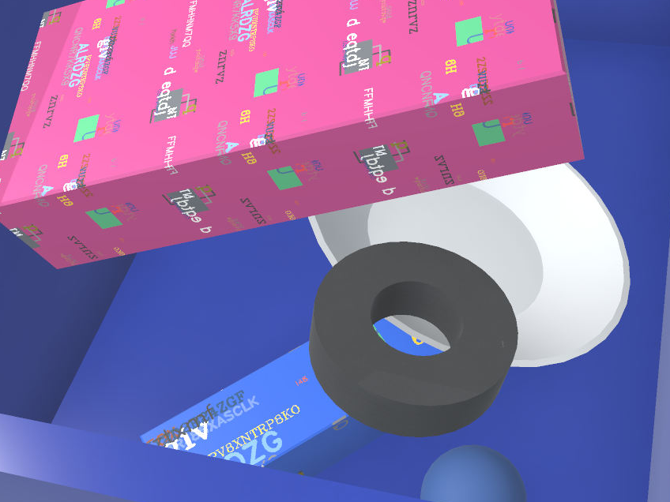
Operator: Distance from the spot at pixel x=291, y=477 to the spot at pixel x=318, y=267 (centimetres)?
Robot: 30.1
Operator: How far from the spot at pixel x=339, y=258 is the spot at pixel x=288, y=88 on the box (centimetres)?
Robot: 10
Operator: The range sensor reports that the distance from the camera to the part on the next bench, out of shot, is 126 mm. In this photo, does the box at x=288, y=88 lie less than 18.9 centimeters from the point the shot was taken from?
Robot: no
